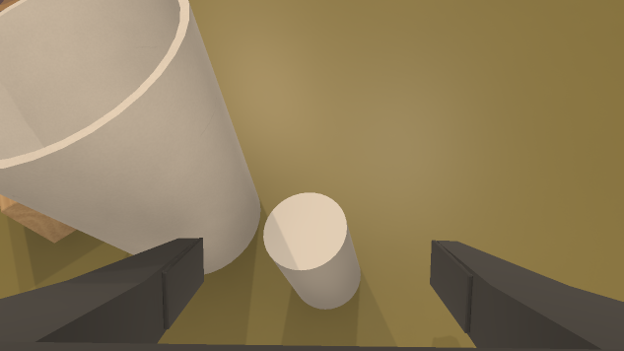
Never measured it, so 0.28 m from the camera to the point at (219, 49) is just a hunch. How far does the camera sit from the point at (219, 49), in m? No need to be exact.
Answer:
Around 0.3 m.
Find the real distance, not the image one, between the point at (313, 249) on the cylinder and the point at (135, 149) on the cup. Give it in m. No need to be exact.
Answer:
Around 0.07 m.
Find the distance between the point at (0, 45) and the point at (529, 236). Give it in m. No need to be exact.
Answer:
Around 0.22 m.
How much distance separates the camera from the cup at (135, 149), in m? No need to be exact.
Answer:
Around 0.12 m.
